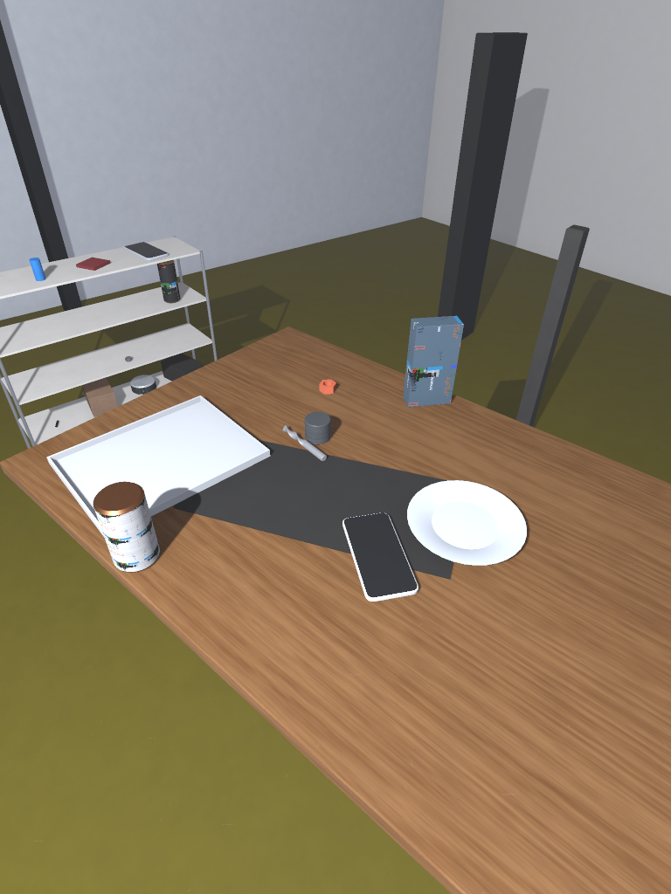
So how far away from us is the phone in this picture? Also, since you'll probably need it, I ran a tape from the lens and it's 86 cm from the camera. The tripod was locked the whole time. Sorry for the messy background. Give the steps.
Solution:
Distance = 86.0 cm (as stated)
Answer: 86.0 cm
